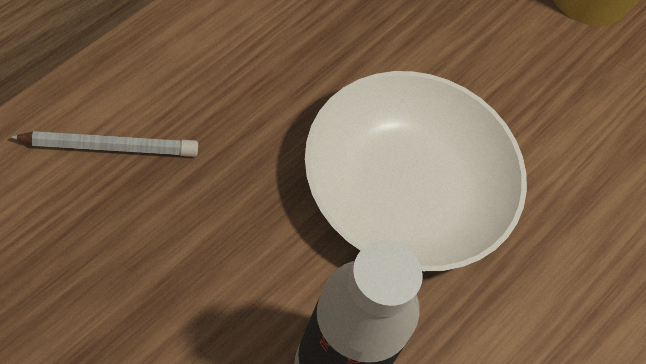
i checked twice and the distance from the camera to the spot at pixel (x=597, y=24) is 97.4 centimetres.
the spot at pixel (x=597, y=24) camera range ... 97.4 centimetres
